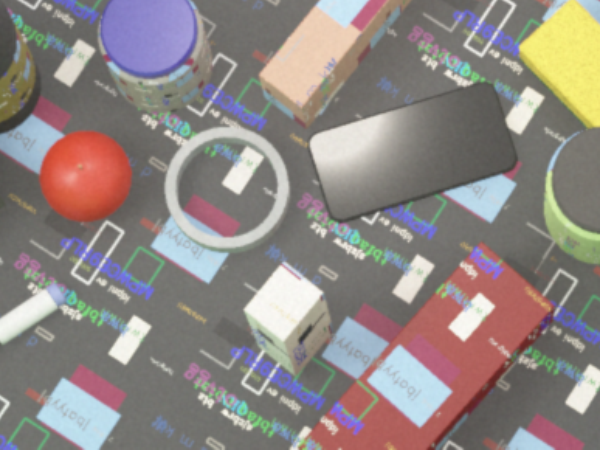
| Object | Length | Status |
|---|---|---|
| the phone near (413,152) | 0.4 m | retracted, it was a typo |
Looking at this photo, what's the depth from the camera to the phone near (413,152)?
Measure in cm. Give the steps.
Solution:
True span ≈ 14.7 cm
Opposite edges: (318, 181), (506, 123)
Span in pixels = sqrt((506 - 318)^2 + (181 - 123)^2) = 197 px
Focal length ≈ 3790 px
Distance from the camera = focal length * true span / span in pixels = 3790 * 14.7 / 197 = 282.8 cm
